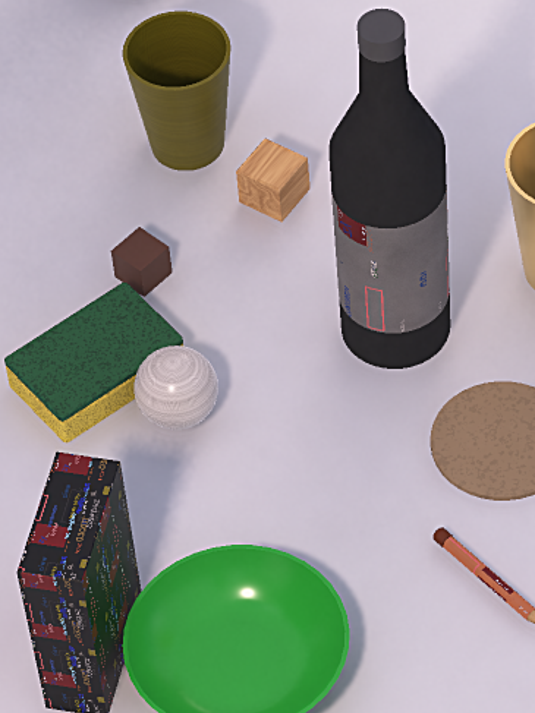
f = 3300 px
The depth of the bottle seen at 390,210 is 213 cm.
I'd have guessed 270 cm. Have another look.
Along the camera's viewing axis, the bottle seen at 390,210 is 213 cm out.
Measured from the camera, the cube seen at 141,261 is 230 cm away.
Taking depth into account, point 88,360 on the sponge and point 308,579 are 23 cm apart.
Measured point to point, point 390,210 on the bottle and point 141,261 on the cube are 24 cm apart.
